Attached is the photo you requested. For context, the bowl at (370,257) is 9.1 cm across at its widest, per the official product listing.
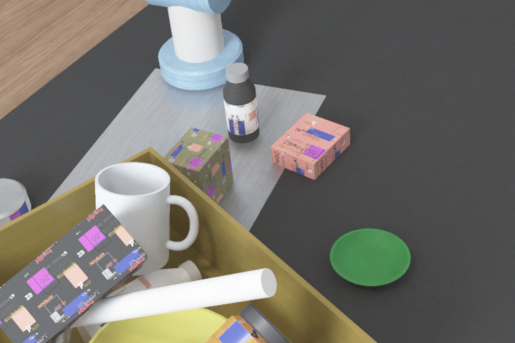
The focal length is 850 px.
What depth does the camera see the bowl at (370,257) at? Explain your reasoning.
Real size = 9.1 cm (your figure)
Edge pixels: (330, 257), (410, 257)
Apparent size = 410 − 330 = 80 px
Depth = focal length × real size / apparent size = 850 × 9.1 / 80 = 96.7 cm
